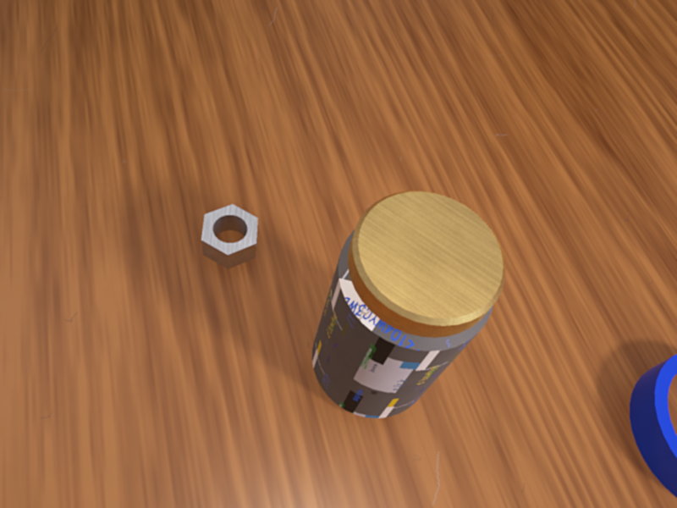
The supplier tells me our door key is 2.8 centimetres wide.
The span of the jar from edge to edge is 6.1 centimetres.
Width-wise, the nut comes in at 3.1 centimetres.
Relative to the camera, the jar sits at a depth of 20.7 centimetres.
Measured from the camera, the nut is 34.8 centimetres away.
